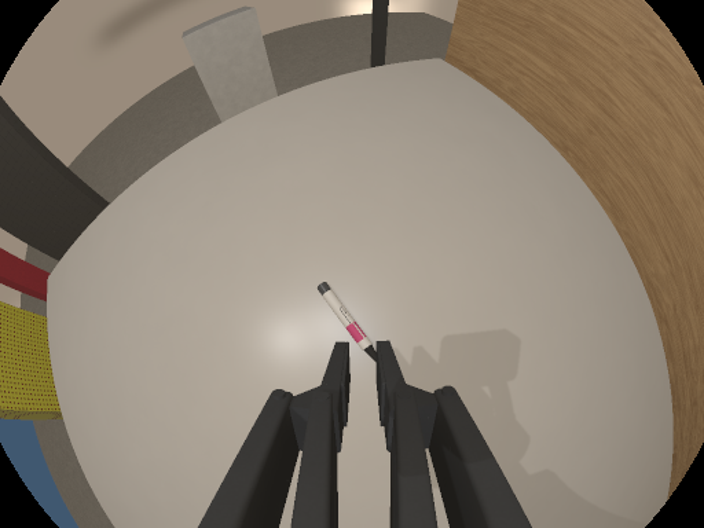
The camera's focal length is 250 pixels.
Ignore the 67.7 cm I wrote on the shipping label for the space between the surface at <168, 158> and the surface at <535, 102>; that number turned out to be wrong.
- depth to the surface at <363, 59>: 200.6 cm
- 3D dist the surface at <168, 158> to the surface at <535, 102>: 69.1 cm
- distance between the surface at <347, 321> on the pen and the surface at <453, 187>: 20.1 cm
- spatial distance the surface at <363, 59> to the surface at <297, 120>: 261.5 cm
